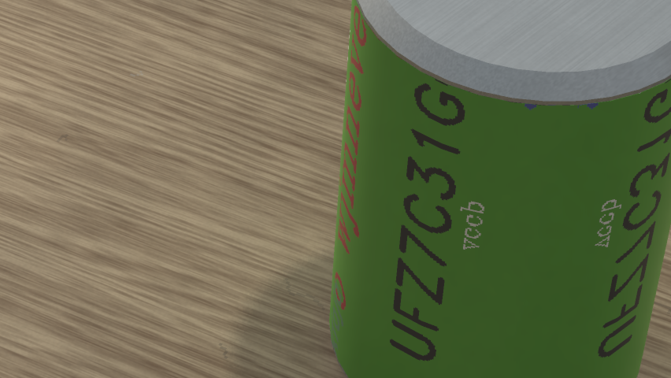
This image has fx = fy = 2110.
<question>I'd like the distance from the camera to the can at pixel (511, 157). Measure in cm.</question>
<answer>41.7</answer>
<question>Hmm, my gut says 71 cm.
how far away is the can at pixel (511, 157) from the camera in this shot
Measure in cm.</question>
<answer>41.7</answer>
